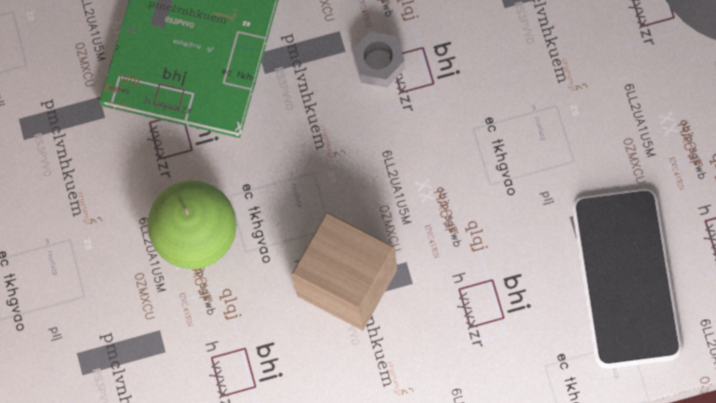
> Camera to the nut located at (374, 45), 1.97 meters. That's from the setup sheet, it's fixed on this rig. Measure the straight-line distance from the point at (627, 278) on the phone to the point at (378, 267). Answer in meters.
0.21 meters
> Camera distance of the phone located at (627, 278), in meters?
1.91 meters
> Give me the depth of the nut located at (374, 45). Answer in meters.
1.97 meters
